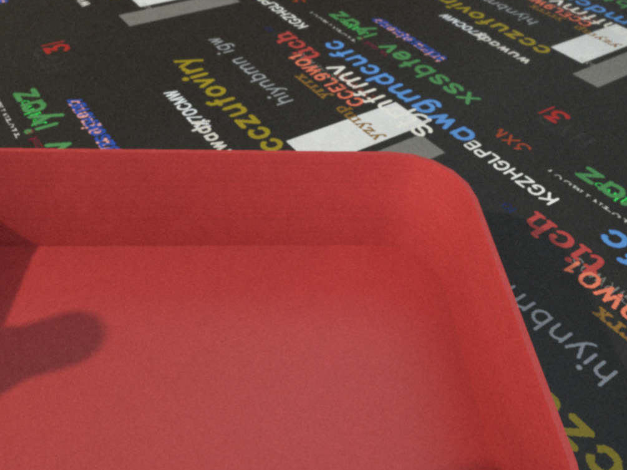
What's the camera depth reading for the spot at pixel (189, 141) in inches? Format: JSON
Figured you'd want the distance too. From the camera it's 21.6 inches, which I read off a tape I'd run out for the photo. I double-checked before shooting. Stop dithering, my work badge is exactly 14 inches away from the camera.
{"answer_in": 21.6}
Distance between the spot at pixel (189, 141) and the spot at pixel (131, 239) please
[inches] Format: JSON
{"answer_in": 5.6}
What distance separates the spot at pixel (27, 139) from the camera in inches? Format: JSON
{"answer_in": 21.3}
